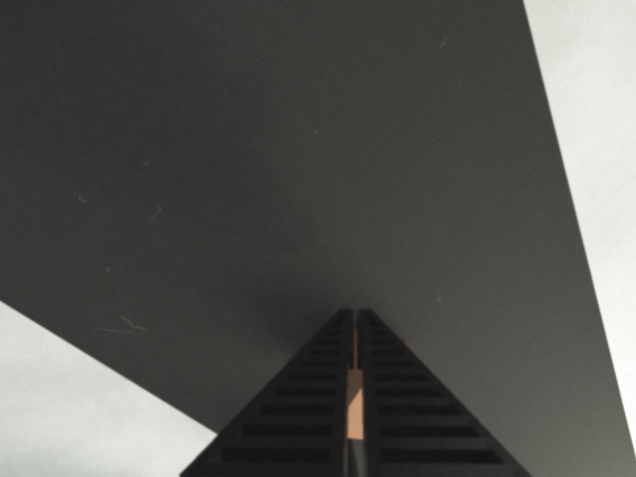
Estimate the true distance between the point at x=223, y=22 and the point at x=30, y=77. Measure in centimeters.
5.6 cm
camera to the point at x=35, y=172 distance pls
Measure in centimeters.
12.4 cm
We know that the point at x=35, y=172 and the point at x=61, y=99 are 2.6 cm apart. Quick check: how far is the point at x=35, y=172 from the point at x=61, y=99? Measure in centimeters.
2.6 cm
